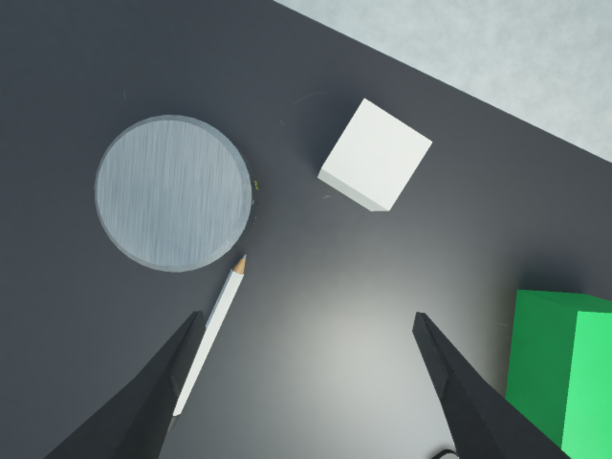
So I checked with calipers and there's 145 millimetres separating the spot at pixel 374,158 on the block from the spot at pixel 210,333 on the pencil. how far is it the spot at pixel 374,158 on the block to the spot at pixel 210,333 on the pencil I get 145 millimetres.
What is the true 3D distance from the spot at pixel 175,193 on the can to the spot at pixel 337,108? I get 112 millimetres.
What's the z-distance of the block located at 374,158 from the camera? 155 millimetres from the camera.
